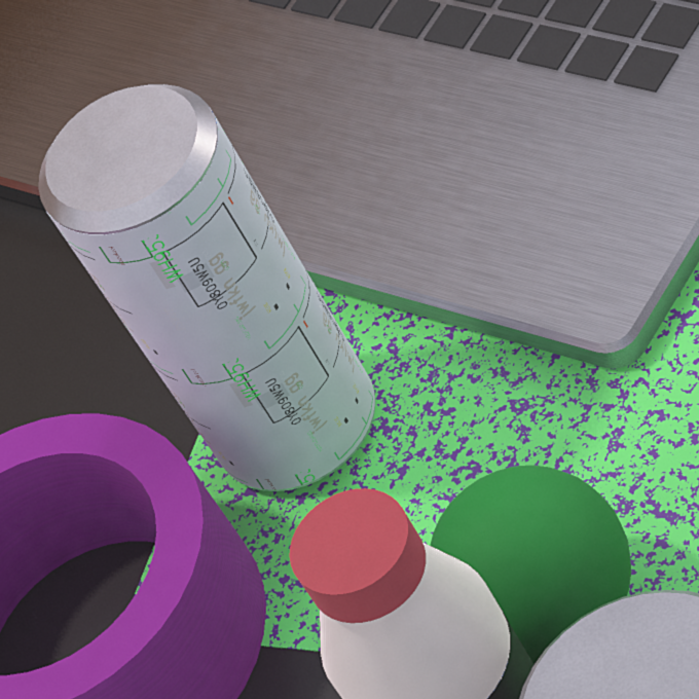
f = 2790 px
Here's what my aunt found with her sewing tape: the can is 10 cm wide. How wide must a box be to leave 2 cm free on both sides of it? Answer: That comes to 14 cm.
